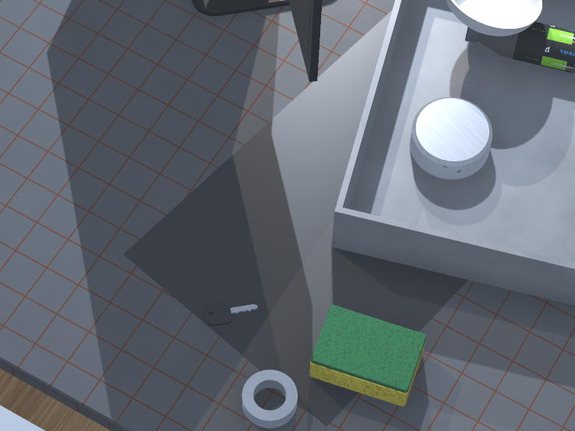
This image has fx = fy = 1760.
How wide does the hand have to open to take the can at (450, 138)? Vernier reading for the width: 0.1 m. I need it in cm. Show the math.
Actual size ≈ 10.0 cm (given)
Answer: 10.0 cm
